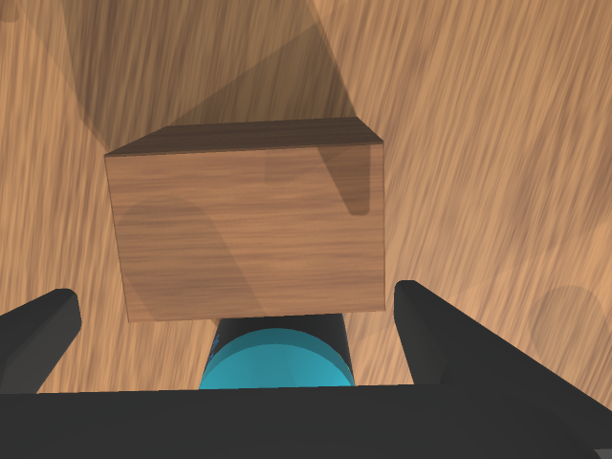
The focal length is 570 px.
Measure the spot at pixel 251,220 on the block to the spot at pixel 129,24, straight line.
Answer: Straight line: 0.111m.
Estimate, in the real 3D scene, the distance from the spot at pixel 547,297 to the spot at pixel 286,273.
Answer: Around 0.145m.
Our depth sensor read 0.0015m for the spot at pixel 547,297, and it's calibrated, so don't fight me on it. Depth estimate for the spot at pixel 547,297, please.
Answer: Roughly 0.254m. The 0.0015m figure must have the wrong number or unit.
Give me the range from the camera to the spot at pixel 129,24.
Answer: I'd estimate 0.22m.
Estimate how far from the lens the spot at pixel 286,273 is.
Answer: Around 0.166m.
